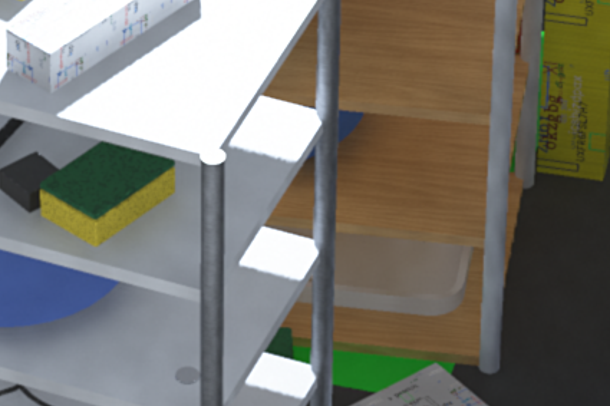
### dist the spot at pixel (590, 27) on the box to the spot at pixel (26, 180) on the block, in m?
About 0.81 m.

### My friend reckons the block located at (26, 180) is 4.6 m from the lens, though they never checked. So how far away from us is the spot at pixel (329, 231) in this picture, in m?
About 4.69 m.

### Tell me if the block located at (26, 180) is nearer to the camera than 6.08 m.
Yes.

